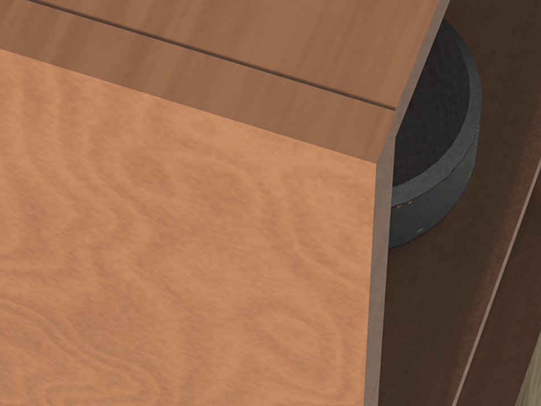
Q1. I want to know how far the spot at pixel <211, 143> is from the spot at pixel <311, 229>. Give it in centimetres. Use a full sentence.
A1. A straight line from the spot at pixel <211, 143> to the spot at pixel <311, 229> would be 2.7 centimetres long.

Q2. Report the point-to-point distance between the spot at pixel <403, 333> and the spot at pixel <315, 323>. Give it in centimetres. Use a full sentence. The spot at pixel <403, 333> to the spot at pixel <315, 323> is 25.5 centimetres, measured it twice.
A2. Measured in 3D, the distance from the spot at pixel <403, 333> to the spot at pixel <315, 323> is 25.5 centimetres.

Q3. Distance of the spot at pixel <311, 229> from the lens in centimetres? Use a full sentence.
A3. Measured from the camera, the spot at pixel <311, 229> is 41 centimetres away.

